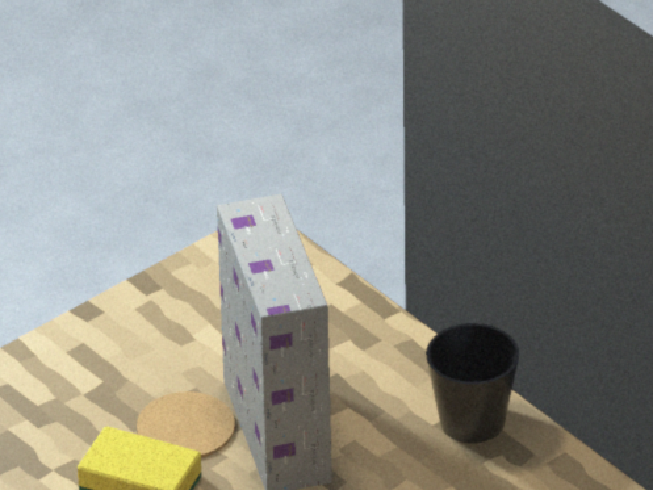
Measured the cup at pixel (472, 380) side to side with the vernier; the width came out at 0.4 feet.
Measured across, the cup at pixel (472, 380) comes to 0.4 feet.
